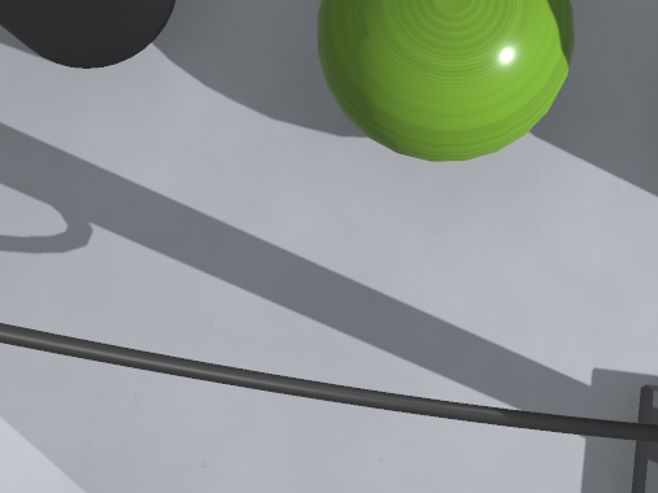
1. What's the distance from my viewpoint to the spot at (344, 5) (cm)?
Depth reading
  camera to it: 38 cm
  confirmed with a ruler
38 cm.
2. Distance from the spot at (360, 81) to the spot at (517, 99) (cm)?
3.6 cm.
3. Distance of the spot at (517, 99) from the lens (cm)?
37.8 cm.
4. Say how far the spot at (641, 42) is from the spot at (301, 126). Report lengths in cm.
9 cm.
